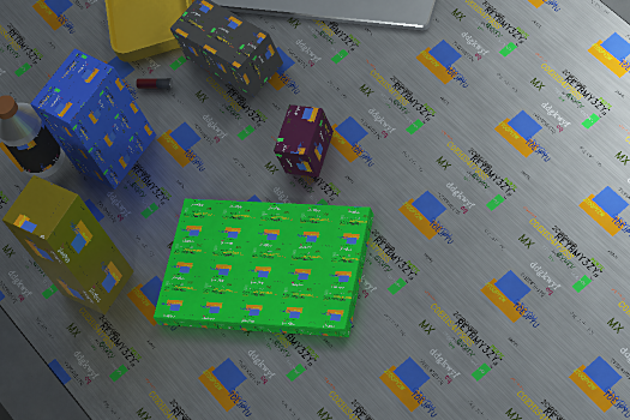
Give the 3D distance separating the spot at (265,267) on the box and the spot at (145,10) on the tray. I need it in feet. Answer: 1.6
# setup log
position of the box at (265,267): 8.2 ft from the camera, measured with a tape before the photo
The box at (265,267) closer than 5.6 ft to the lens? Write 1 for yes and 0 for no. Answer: 0
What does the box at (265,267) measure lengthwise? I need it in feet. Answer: 0.9
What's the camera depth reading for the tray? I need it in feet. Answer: 9.2
